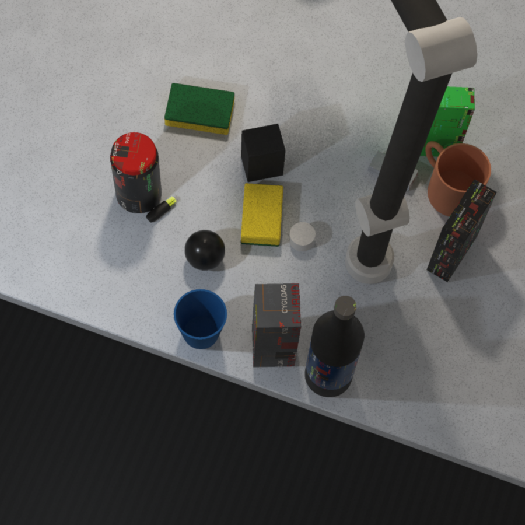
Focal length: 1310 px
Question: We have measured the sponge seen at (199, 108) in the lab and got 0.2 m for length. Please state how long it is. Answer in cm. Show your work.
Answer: Real span ≈ 20.0 cm (from the question)
No estimate is needed, so the answer is 20.0 cm.
